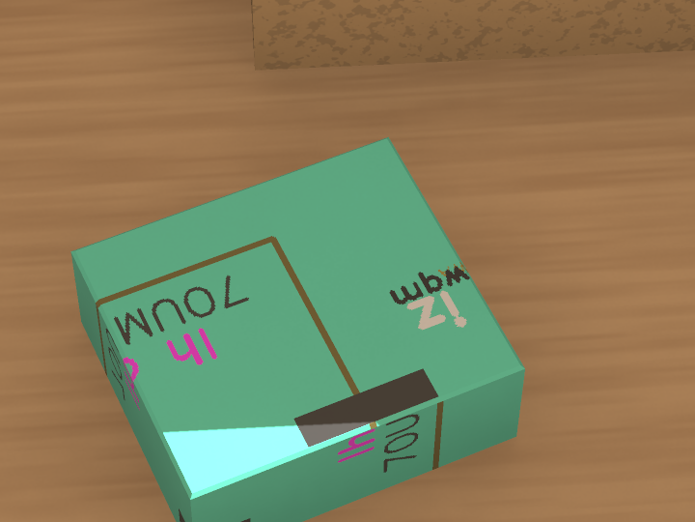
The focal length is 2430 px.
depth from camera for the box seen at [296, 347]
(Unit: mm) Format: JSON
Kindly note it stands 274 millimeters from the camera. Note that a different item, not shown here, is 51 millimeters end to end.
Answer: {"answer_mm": 274}
